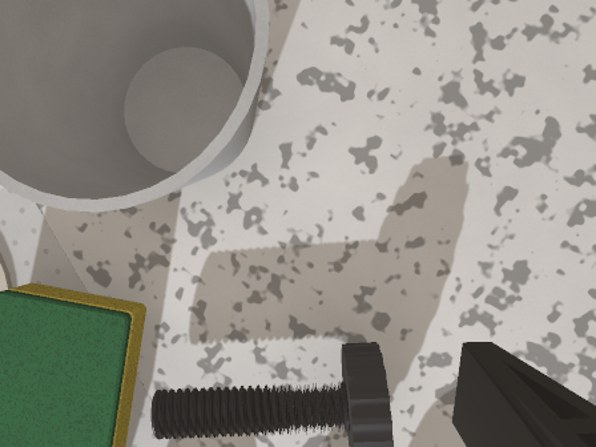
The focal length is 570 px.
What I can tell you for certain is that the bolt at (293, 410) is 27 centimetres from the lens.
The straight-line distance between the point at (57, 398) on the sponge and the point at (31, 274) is 7 centimetres.
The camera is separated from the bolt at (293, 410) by 27 centimetres.
